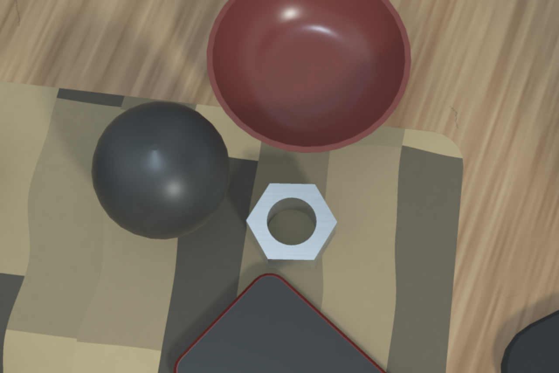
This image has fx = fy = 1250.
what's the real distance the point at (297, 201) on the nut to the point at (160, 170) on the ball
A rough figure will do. 0.08 meters
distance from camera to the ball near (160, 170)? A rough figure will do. 0.57 meters
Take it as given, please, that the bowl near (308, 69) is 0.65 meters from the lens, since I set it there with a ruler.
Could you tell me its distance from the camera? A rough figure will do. 0.65 meters
